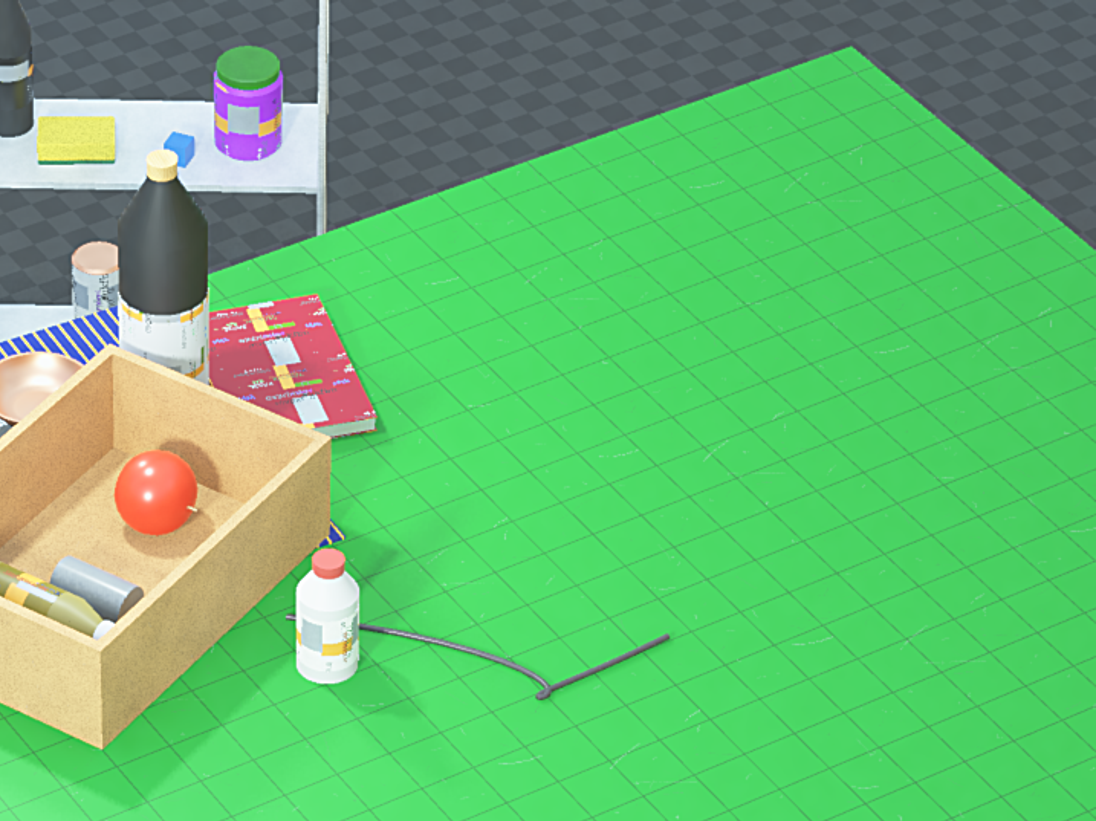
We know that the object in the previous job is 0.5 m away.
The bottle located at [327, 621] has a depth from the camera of 5.1 m.
